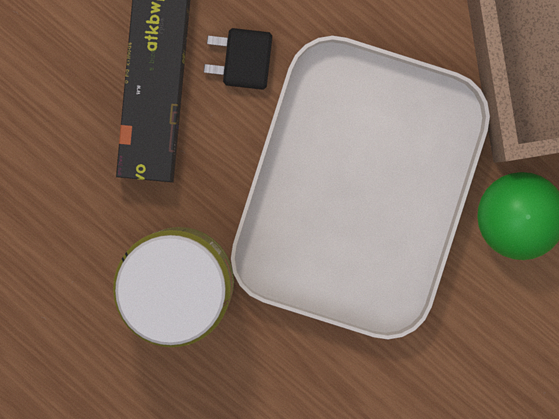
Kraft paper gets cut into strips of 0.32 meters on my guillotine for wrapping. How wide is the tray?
Approx. 0.16 meters
